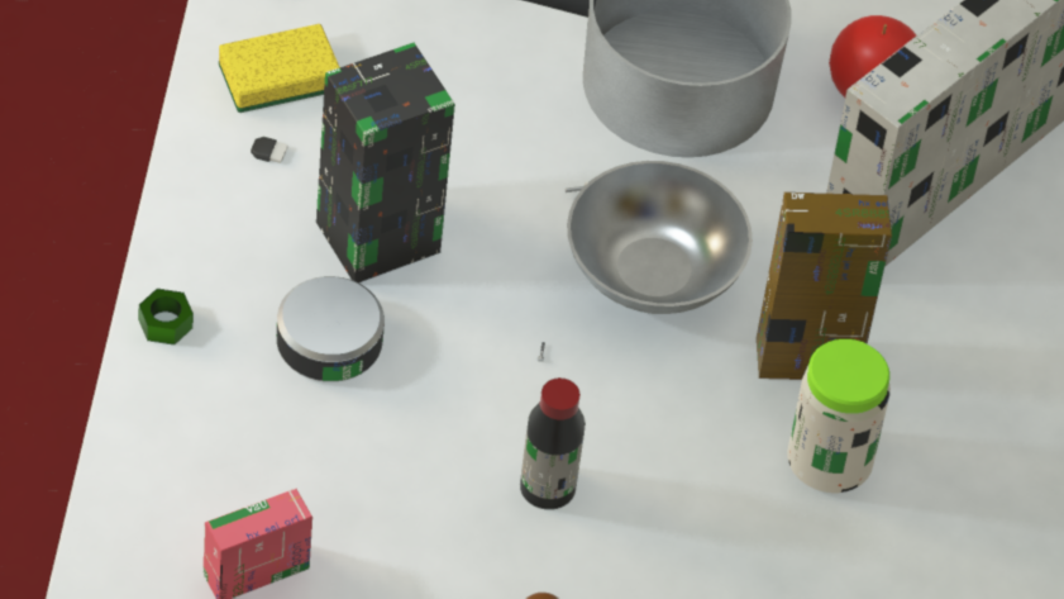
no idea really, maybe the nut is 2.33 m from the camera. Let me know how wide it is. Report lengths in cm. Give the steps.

Depth: about 324.8 cm
Endpoints: (138, 312), (192, 320)
Apparent size = sqrt((192 - 138)^2 + (320 - 312)^2) = 55 px
Focal length: about 4100 px
Physical size = depth * apparent size / focal length = 324.8 * 55 / 4100 = 4.4 cm
